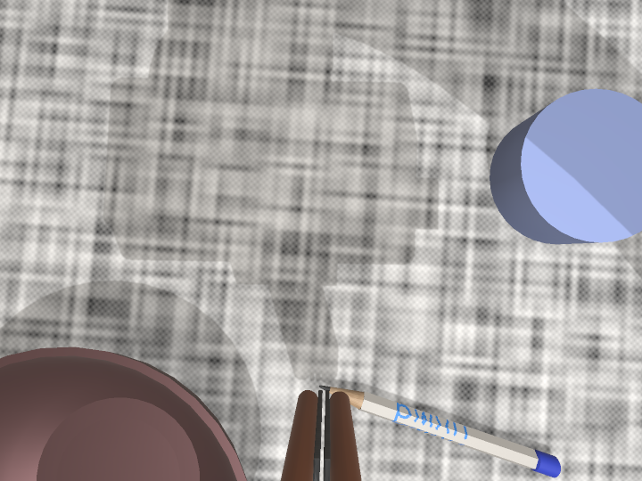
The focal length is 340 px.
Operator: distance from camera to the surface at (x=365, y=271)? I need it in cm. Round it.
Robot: about 15 cm
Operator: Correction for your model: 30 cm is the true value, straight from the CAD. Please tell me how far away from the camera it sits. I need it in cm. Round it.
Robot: 30 cm
